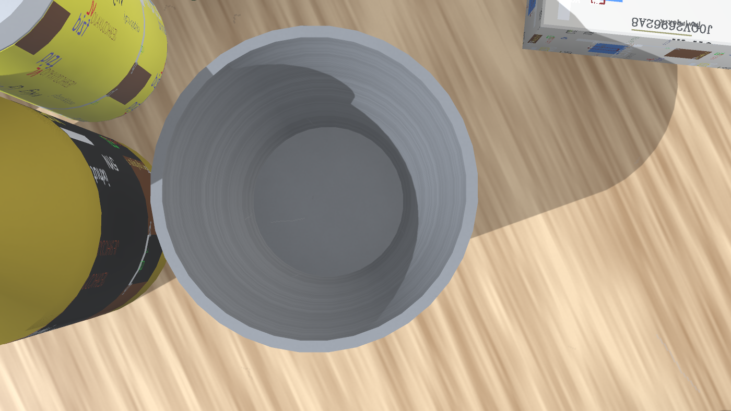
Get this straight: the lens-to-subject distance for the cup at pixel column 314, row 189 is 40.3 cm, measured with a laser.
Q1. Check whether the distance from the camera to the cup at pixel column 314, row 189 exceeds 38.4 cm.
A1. Yep

